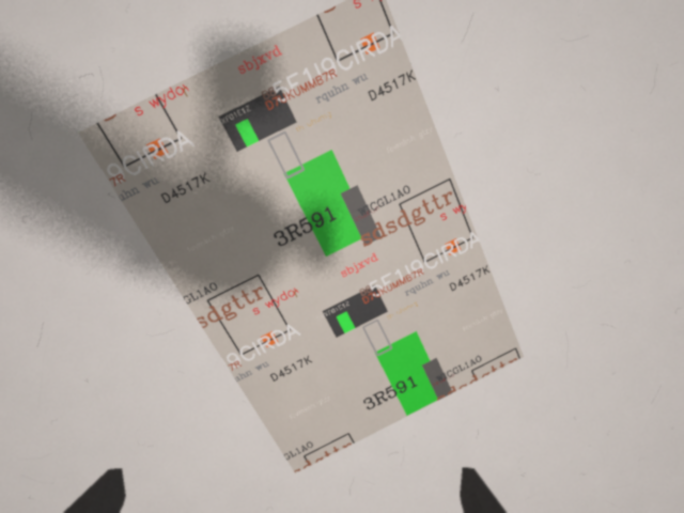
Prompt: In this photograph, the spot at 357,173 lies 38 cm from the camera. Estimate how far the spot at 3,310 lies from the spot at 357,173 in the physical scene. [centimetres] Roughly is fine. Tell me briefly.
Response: Straight line: 30 cm.

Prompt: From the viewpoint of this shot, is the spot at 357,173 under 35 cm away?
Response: No.

